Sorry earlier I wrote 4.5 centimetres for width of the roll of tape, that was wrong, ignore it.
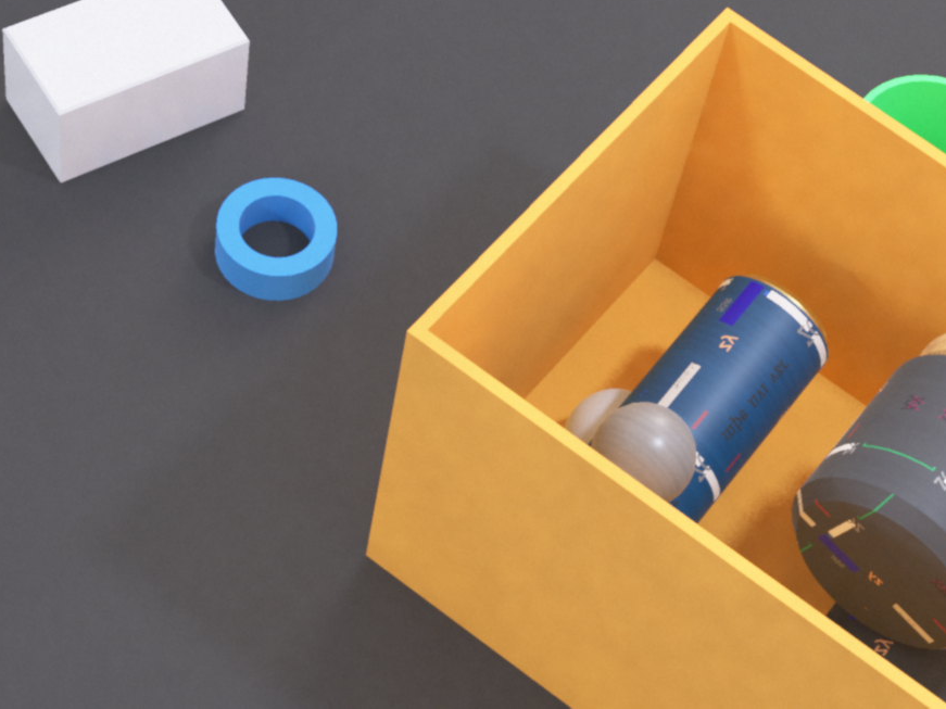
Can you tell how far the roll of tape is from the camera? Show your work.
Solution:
True size ≈ 4.9 cm
Endpoints: (217, 235), (335, 243)
Size in pixels = √((335 - 217)² + (243 - 235)²) = 118 px
Focal length ≈ 2560 px
Distance from the camera = focal length × true size / size in pixels = 2560 × 4.9 / 118 = 106.3 cm
